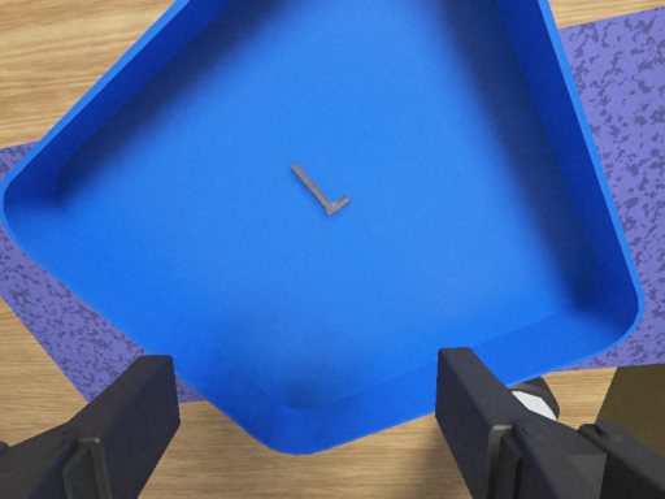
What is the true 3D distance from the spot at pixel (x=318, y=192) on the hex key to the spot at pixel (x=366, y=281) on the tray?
7.6 centimetres

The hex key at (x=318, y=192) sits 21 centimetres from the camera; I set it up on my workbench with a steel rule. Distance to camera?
21 centimetres

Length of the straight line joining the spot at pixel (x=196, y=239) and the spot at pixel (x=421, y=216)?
15 centimetres

